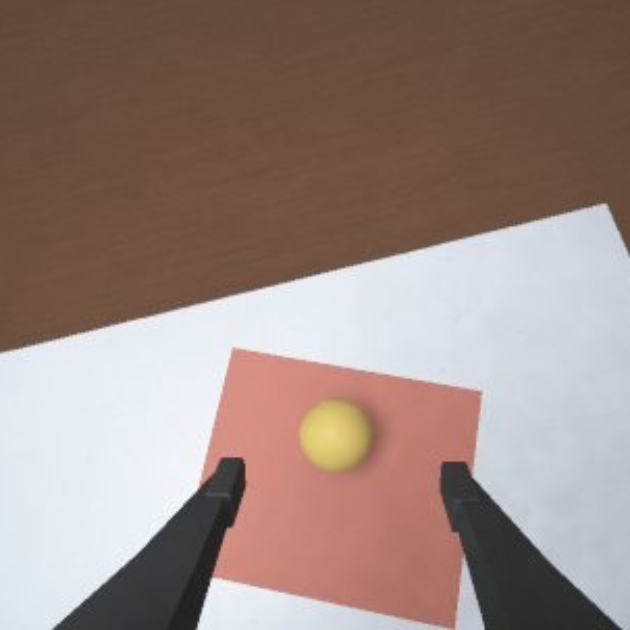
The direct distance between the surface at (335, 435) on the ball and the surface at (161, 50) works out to 1.798 m.
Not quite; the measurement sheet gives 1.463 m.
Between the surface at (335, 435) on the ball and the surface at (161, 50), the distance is 1.463 m.
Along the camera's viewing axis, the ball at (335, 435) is 0.35 m out.
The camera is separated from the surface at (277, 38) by 1.474 m.
